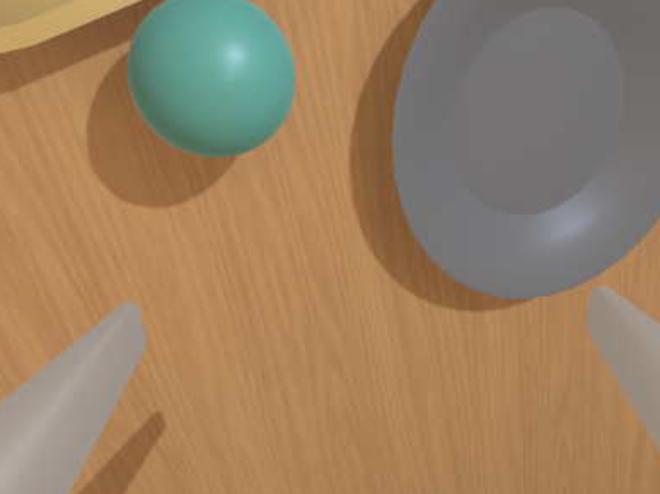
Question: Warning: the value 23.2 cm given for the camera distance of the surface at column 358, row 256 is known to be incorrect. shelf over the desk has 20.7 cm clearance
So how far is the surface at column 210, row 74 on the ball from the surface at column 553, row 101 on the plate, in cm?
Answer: approx. 18.2 cm

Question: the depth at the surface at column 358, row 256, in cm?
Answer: approx. 27.6 cm

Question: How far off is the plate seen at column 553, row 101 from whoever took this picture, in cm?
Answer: approx. 27.3 cm

